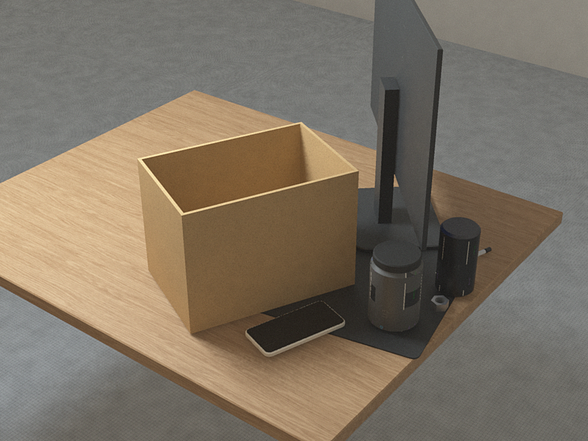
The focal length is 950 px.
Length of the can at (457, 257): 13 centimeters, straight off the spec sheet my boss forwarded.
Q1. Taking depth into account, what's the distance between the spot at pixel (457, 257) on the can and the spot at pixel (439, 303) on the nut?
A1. Straight line: 8 centimeters.

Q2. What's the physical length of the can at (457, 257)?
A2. That's given as 13 centimeters.

